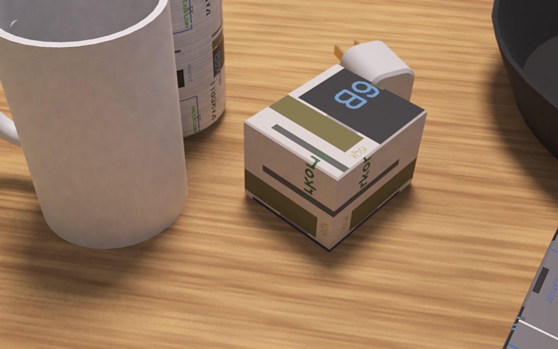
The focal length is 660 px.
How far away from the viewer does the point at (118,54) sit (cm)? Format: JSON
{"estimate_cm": 23.1}
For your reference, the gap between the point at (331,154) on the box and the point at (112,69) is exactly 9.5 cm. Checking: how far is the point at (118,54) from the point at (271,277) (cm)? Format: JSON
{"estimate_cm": 11.4}
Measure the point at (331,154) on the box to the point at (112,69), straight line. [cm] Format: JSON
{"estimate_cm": 9.5}
